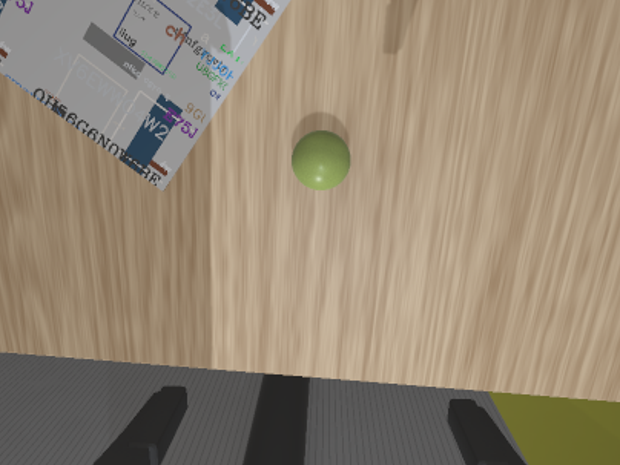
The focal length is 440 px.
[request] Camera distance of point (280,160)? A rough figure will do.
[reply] 12 in.
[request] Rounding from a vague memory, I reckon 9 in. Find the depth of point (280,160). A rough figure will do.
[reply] 12 in.
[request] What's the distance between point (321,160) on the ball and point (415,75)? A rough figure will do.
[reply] 4 in.
